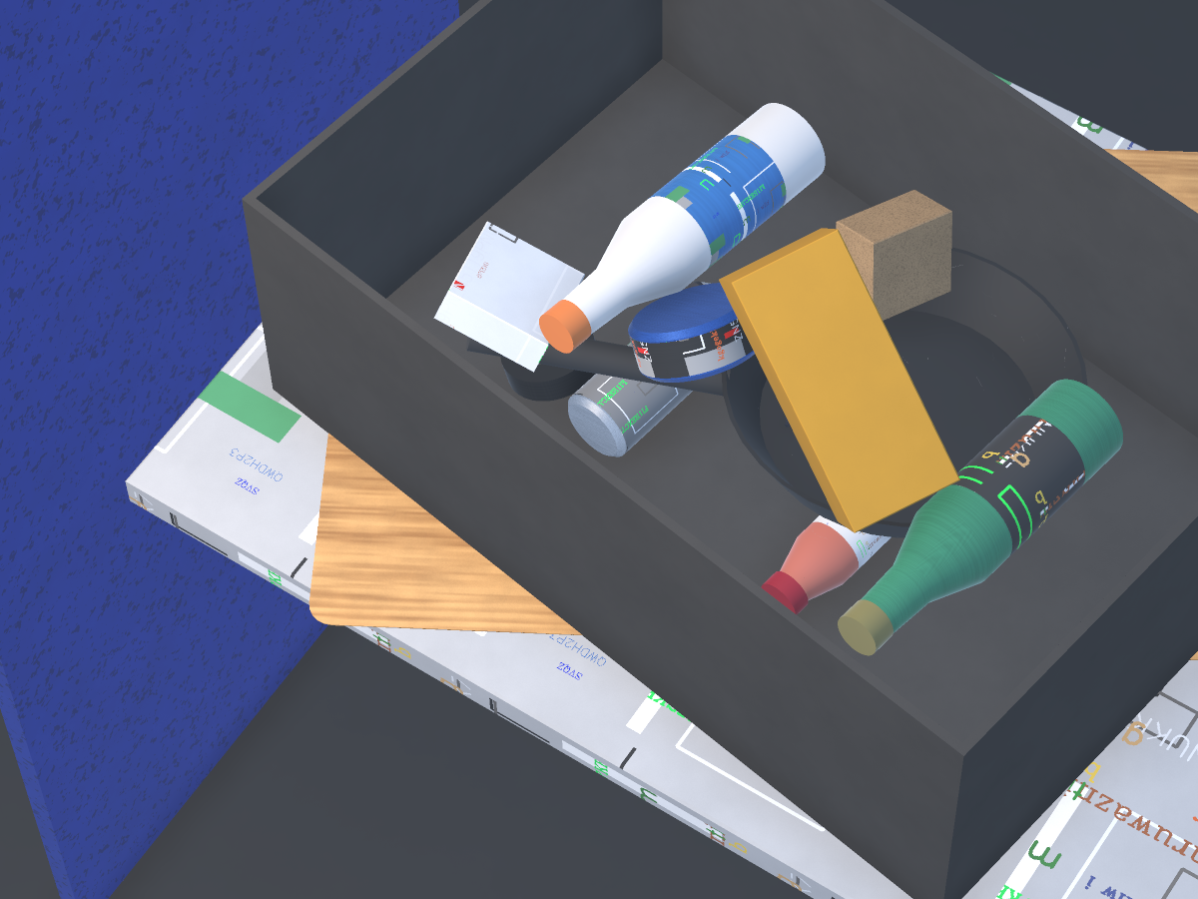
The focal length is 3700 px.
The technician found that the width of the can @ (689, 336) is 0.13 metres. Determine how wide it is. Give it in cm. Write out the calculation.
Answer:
True span ≈ 13.0 cm (given)
Answer: 13.0 cm
